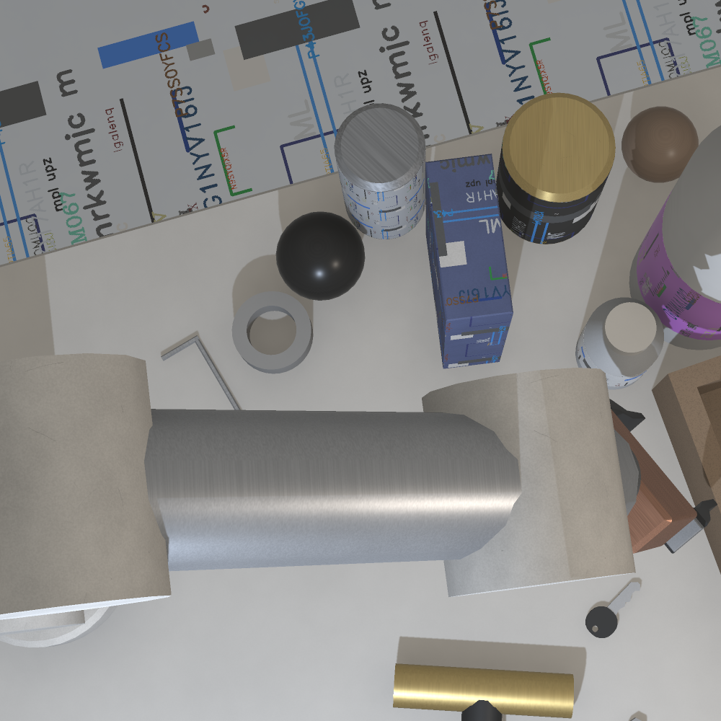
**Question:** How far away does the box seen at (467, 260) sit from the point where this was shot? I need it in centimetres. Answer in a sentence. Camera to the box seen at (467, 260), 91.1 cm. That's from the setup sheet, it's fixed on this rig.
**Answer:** Seen from the camera, the box seen at (467, 260) lies at a depth of 91.1 cm.

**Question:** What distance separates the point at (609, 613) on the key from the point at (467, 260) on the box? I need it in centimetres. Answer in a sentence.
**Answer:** Measured in 3D, the distance from the point at (609, 613) on the key to the point at (467, 260) on the box is 27.5 cm.

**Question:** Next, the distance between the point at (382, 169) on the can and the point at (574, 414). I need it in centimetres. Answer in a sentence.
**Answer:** A string stretched from the point at (382, 169) on the can to the point at (574, 414) would measure 28.5 cm.

